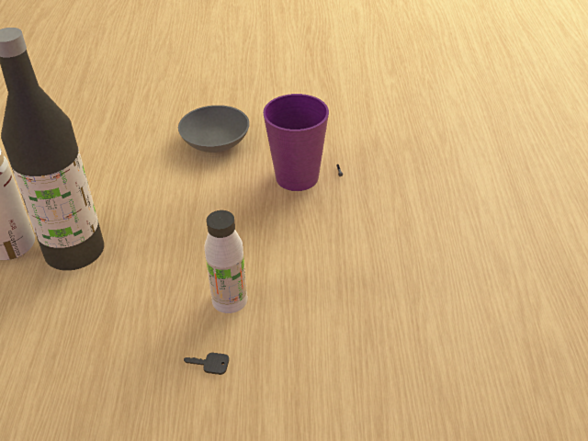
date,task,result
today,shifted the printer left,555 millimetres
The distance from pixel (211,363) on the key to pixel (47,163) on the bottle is 281 millimetres.
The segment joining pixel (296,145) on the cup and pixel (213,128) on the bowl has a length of 218 millimetres.
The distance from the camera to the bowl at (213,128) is 1103 millimetres.
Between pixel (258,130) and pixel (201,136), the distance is 88 millimetres.
